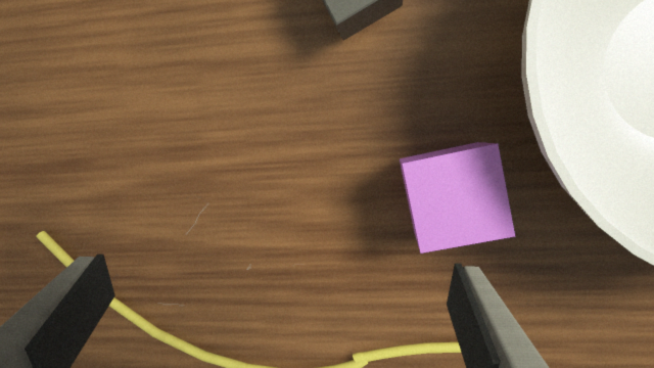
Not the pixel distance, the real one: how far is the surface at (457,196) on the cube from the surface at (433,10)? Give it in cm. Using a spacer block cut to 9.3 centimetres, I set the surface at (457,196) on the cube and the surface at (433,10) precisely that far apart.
9.3 centimeters
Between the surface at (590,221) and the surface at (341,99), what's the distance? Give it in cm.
13.4 centimeters
